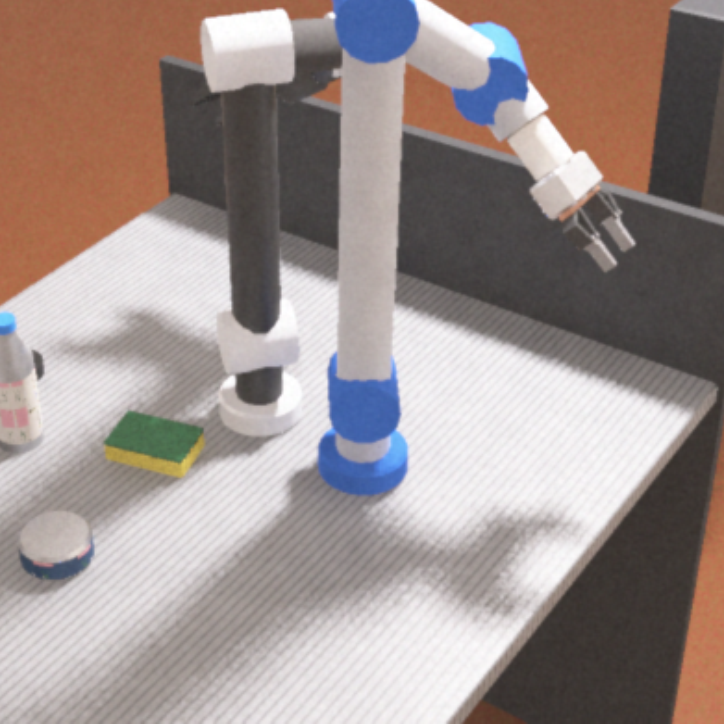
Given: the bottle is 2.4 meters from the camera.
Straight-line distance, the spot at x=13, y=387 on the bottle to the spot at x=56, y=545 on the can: 0.3 meters.
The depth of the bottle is 2.4 meters.
